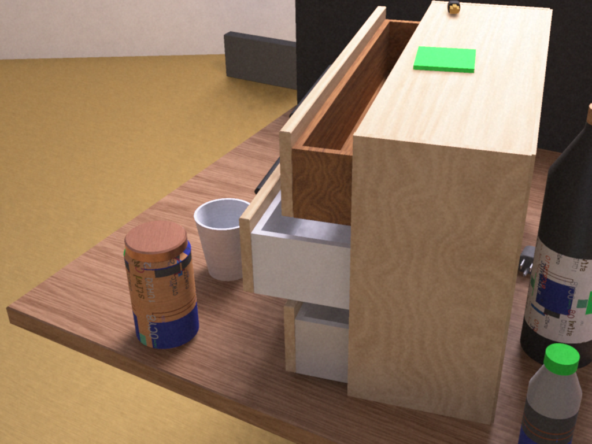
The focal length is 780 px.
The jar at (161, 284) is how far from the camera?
89.7 centimetres
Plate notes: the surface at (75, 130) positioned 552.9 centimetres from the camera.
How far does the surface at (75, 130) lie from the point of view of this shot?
552.9 centimetres
